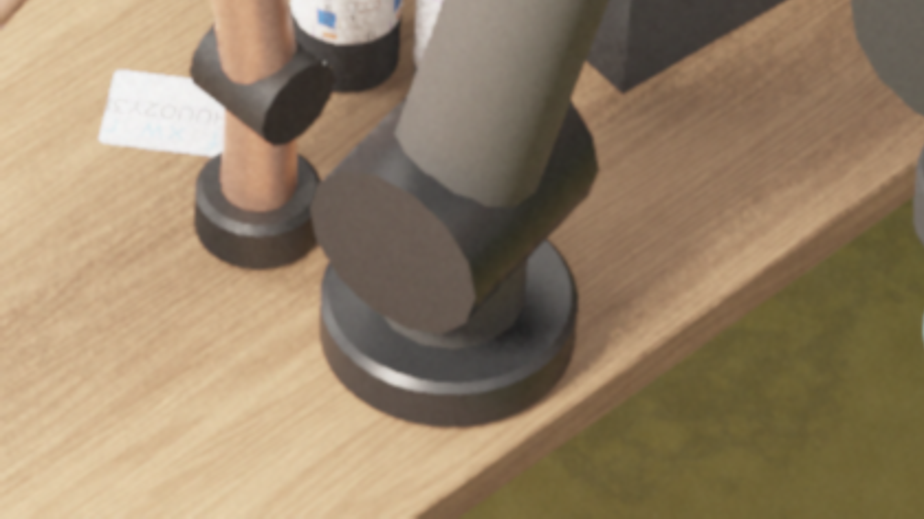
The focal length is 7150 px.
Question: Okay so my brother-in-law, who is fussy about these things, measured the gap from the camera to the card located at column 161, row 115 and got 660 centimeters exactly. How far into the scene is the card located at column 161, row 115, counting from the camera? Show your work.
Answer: Depth: about 660.0 cm (your figure)
There's nothing to calculate: the depth is 660.0 cm.
